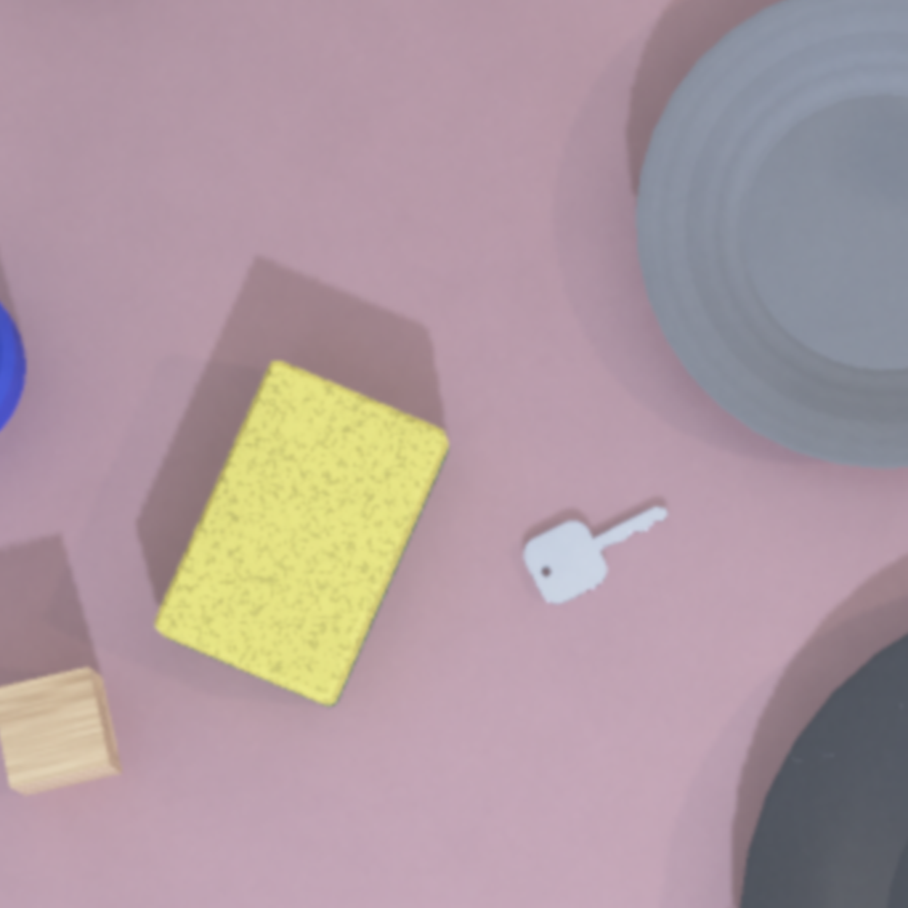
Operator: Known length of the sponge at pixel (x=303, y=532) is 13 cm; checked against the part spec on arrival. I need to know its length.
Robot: 13 cm
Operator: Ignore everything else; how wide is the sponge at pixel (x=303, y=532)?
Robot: 9 cm
